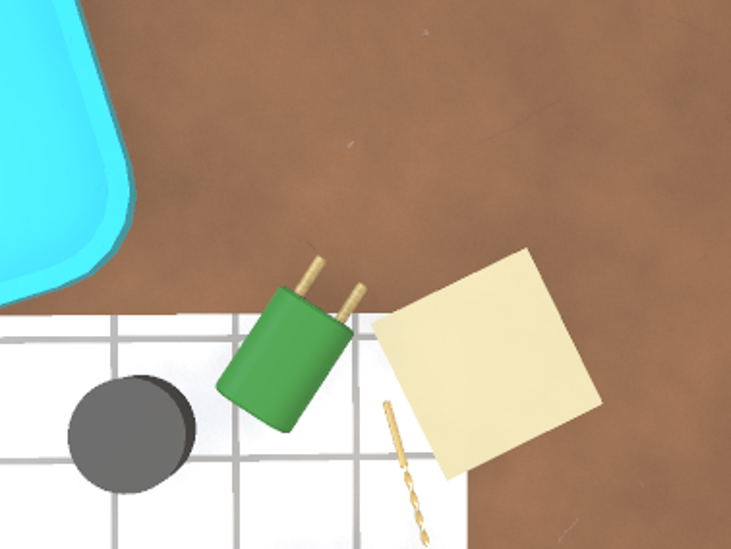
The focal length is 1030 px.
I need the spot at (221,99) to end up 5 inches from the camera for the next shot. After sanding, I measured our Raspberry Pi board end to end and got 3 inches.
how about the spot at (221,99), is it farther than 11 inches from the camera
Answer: yep
